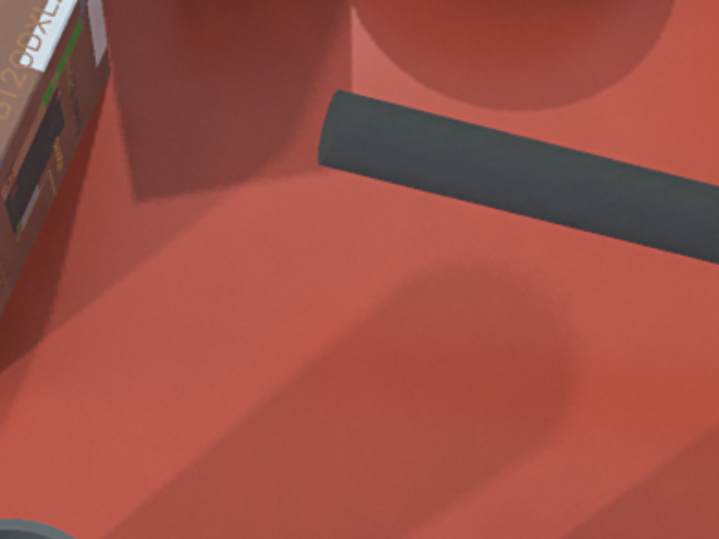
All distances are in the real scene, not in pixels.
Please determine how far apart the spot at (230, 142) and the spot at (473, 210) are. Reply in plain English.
The distance is about 87 mm.
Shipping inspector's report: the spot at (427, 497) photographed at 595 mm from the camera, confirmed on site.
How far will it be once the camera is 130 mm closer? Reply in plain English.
That would be 465 mm.
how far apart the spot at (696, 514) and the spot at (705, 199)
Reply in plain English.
127 mm
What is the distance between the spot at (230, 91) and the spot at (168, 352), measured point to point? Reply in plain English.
It comes to 97 mm.
